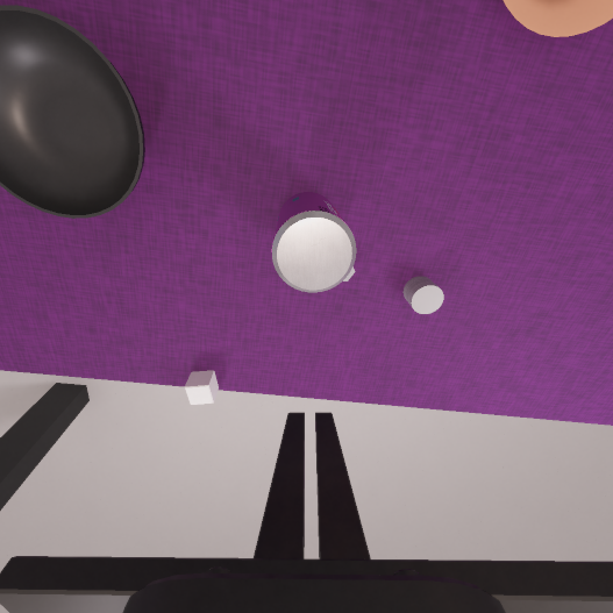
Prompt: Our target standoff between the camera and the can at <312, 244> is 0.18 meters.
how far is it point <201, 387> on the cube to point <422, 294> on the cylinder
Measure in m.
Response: 0.305 meters

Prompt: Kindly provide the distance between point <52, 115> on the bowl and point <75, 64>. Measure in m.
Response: 0.053 meters

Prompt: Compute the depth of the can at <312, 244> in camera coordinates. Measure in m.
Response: 0.227 meters

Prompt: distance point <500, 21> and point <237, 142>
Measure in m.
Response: 0.258 meters

